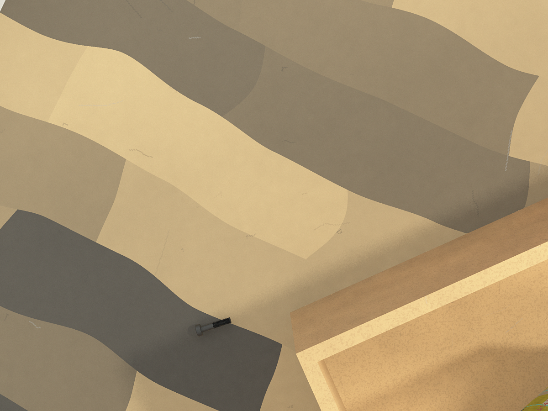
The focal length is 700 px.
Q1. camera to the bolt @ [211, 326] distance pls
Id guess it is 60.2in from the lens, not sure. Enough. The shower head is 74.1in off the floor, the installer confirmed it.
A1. 17.1in

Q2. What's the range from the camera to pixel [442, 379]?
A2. 17.2in

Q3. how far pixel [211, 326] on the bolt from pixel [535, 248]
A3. 8in

